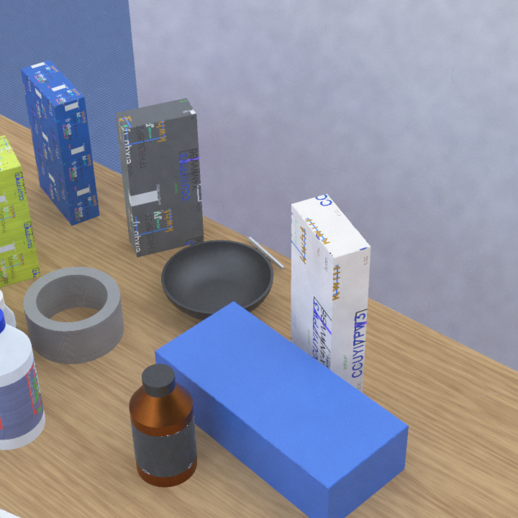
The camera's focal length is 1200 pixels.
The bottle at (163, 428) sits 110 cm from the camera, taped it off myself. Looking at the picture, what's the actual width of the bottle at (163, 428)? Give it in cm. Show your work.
Depth = 110.0 cm (your figure)
Endpoints: (132, 428), (193, 422)
Size in pixels = sqrt((193 - 132)^2 + (428 - 422)^2) = 61 px
Real size = depth * size in pixels / focal length = 110.0 * 61 / 1200 = 5.6 cm
